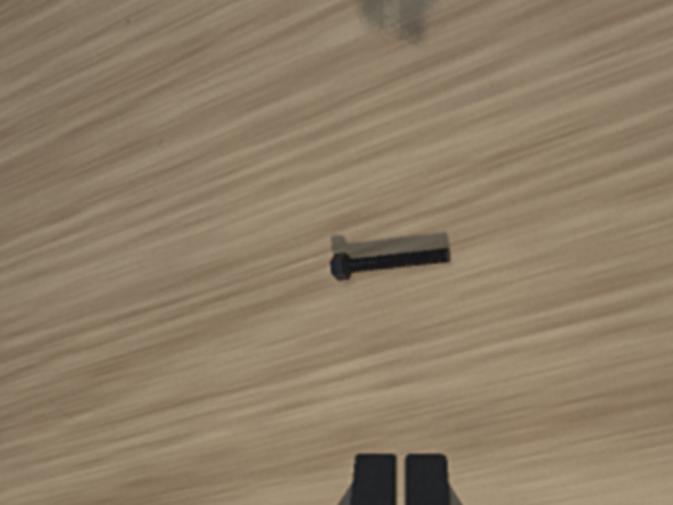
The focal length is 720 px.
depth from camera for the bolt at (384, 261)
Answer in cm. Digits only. 18.1
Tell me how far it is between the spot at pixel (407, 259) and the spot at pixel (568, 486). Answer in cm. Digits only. 6.8
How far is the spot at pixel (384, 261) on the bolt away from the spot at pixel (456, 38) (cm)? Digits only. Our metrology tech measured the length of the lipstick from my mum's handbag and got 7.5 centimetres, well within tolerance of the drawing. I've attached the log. 5.7
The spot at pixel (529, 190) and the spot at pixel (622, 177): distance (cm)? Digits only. 2.1
